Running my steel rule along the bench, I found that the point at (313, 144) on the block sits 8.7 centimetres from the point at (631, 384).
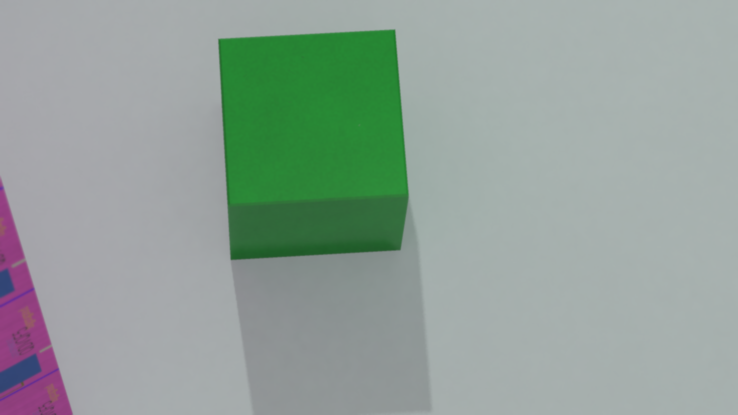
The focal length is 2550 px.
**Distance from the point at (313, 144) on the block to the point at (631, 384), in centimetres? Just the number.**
8.7

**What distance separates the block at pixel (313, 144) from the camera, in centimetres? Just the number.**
51.5

